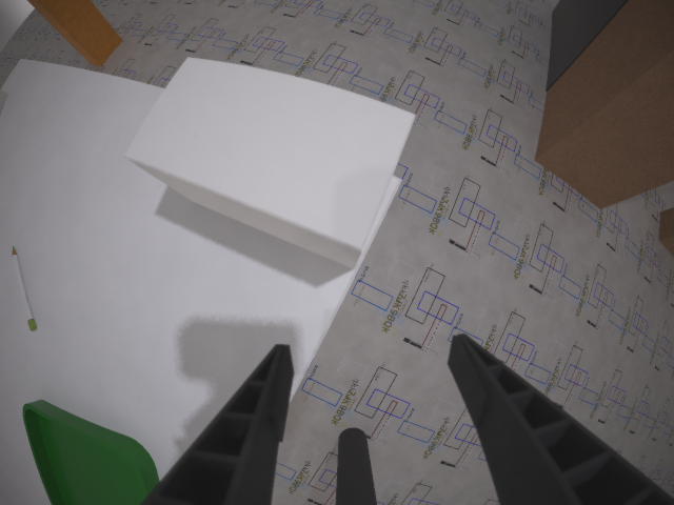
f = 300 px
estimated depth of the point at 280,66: 39.5 inches
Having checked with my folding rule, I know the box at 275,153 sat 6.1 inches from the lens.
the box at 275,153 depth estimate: 6.1 inches
